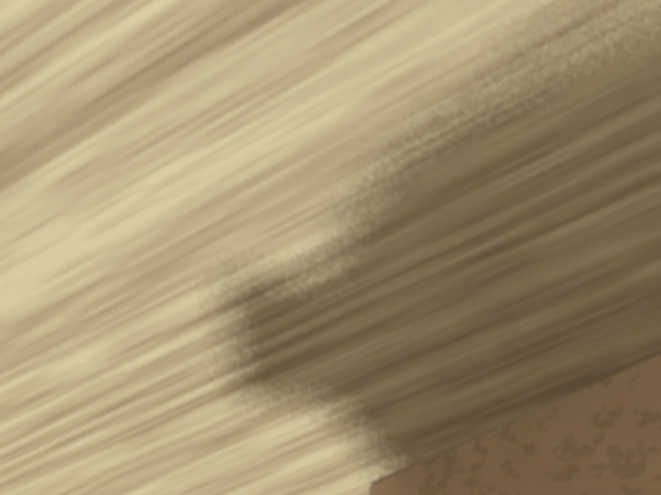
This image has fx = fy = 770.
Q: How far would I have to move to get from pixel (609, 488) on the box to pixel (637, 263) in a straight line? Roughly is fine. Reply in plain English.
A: I get 0.03 m.
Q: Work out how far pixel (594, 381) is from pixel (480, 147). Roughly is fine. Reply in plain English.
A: Roughly 0.05 m.
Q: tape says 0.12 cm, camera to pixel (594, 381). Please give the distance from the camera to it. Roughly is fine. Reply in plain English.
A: I think there's been a mix-up: it looks like 0.12 m, not 0.12 cm.
